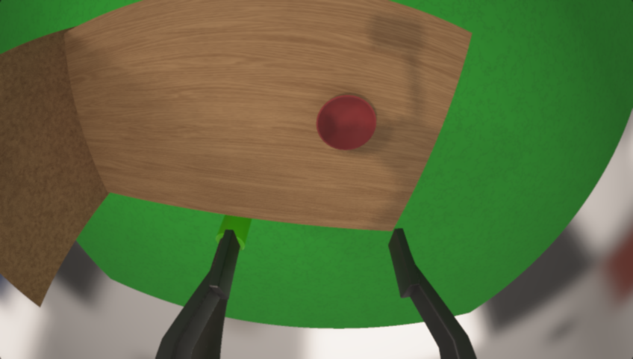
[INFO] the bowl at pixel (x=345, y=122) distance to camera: 39.9 cm
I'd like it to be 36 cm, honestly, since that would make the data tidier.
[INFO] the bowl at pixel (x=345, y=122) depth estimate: 39.9 cm
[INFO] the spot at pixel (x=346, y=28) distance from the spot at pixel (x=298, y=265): 222.9 cm
